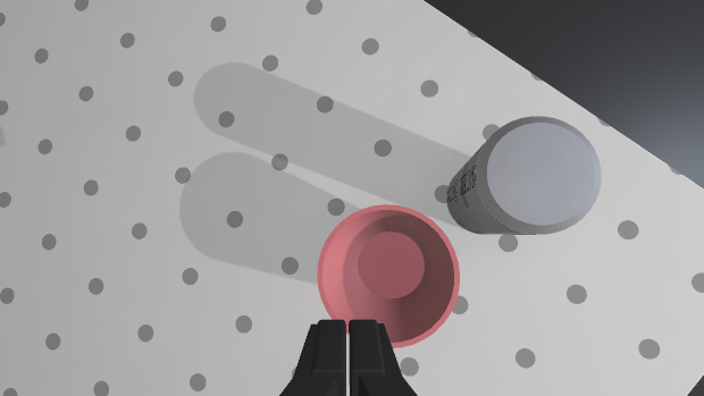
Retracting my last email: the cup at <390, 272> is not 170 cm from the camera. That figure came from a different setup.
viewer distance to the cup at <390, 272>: 31 cm
